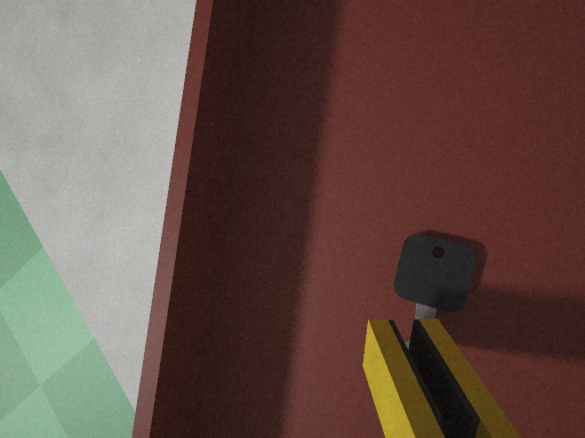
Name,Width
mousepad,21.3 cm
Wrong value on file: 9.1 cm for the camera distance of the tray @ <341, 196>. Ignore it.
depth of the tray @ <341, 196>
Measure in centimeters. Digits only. 12.4
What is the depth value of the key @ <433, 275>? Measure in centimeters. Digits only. 11.2
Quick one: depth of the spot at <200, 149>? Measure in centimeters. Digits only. 10.9
